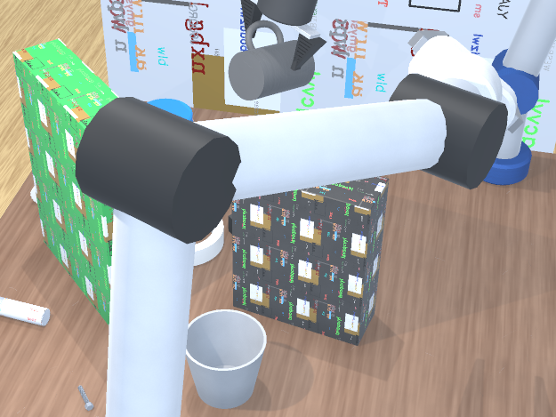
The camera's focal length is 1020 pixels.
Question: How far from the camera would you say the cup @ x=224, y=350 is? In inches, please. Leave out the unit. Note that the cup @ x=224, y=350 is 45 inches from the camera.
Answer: 45

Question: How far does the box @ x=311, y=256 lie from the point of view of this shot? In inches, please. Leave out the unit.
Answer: 44.5

